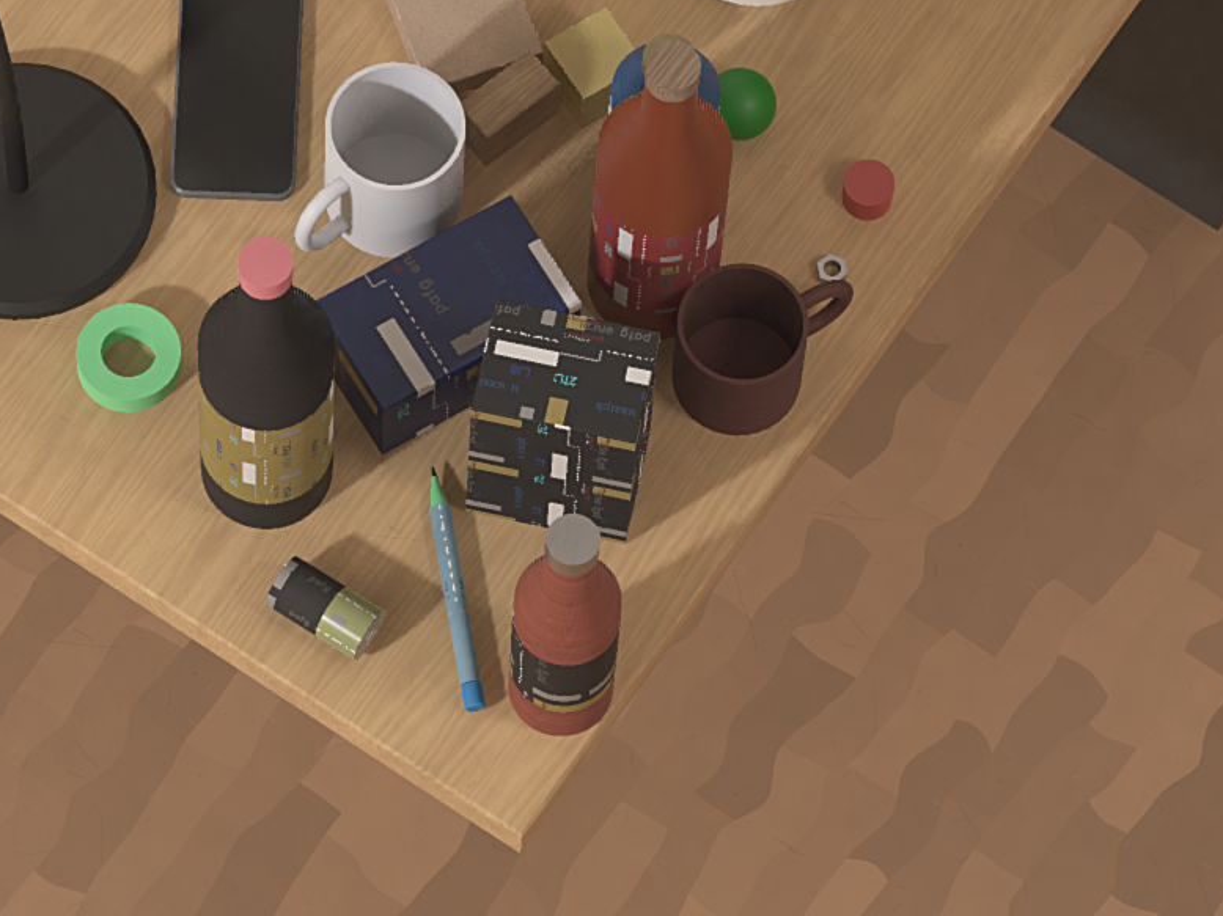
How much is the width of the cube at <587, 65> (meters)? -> Roughly 0.05 m
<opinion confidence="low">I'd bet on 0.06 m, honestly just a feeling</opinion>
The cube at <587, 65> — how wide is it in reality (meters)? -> Roughly 0.05 m
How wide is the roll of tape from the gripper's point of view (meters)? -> Roughly 0.06 m
